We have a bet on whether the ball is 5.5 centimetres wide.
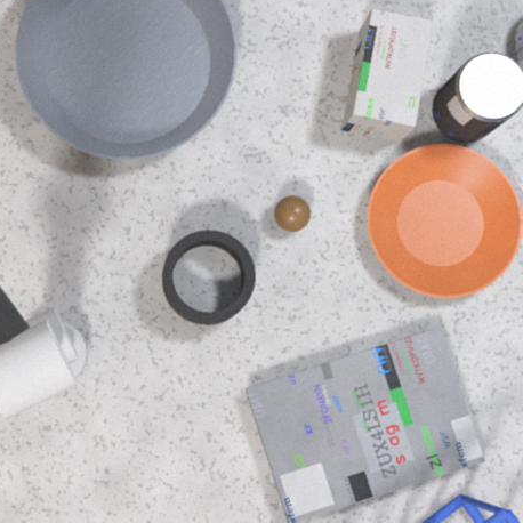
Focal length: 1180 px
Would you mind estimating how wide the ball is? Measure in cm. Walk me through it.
Depth ≈ 126.0 cm
Opposite edges: (274, 213), (310, 213)
Span in the image = 310 − 274 = 36 px
True span = depth × span in the image ÷ focal length = 126.0 × 36 ÷ 1180 = 3.8 cm
